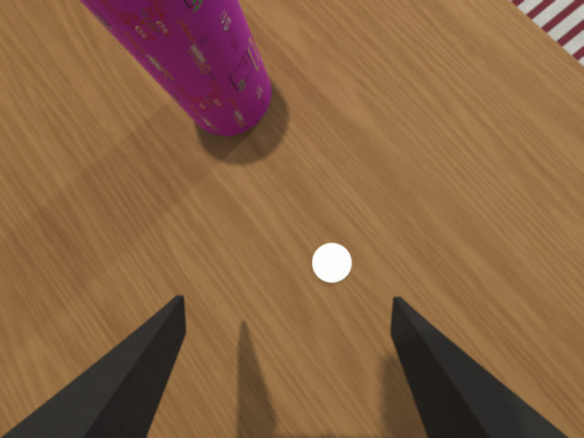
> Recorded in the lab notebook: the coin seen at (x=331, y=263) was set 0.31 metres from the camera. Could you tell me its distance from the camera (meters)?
The stated value is 0.31 metres.
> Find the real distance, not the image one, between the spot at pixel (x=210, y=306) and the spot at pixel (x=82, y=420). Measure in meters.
0.2 metres
